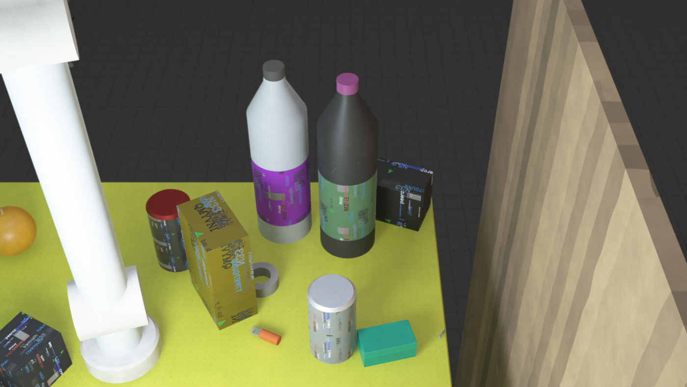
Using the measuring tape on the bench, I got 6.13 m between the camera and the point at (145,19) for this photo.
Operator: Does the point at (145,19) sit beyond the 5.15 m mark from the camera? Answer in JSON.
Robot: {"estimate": true}
